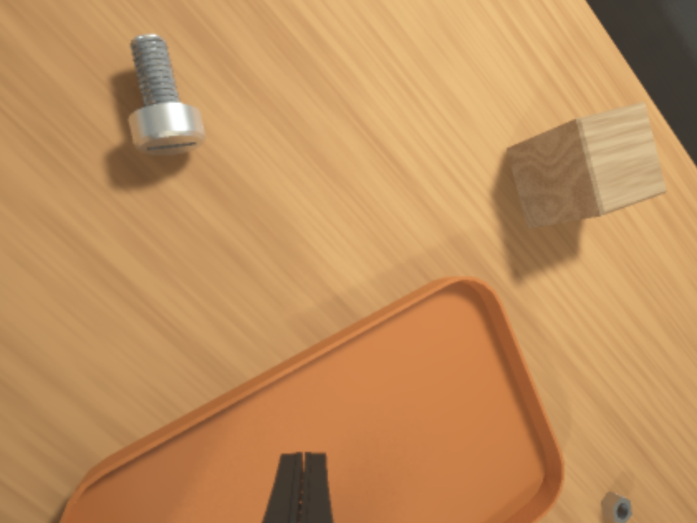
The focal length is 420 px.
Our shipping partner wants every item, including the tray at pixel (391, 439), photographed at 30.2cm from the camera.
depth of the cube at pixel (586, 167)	22.8cm
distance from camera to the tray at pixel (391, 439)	23cm
